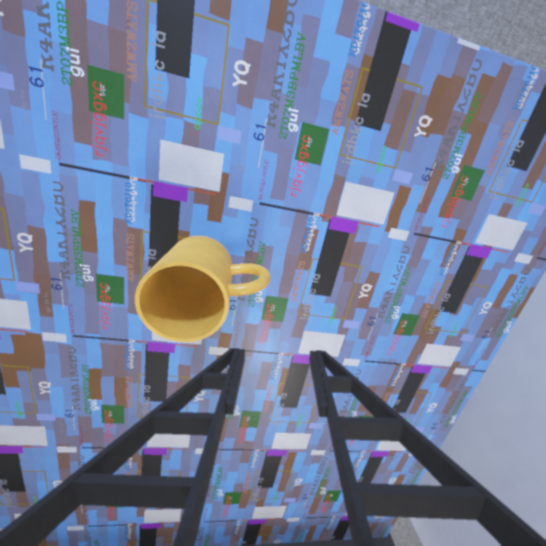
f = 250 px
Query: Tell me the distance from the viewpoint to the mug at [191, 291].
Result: I'd estimate 0.27m.
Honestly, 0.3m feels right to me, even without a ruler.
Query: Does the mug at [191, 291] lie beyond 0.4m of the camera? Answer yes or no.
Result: no
